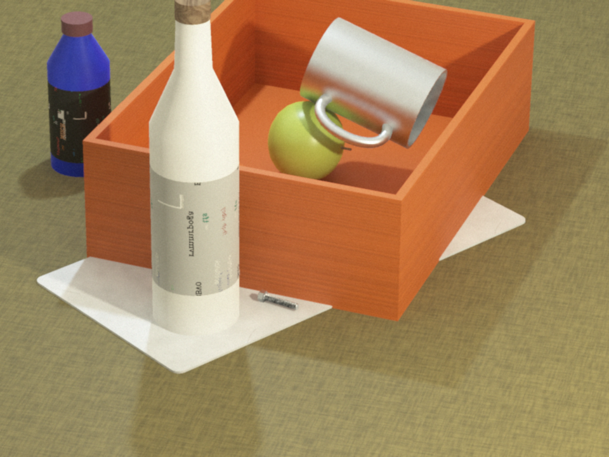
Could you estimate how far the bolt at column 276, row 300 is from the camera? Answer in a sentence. The range from the camera to the bolt at column 276, row 300 is 2.29 meters.
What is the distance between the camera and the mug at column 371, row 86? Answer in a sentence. The distance from the camera to the mug at column 371, row 86 is 2.42 meters.
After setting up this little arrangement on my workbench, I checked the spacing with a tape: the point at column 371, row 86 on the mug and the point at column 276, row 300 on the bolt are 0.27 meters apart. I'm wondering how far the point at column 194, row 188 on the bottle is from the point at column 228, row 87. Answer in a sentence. The segment joining the point at column 194, row 188 on the bottle and the point at column 228, row 87 has a length of 0.49 meters.
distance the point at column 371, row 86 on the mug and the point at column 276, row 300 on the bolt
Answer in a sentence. A straight line from the point at column 371, row 86 on the mug to the point at column 276, row 300 on the bolt would be 0.27 meters long.
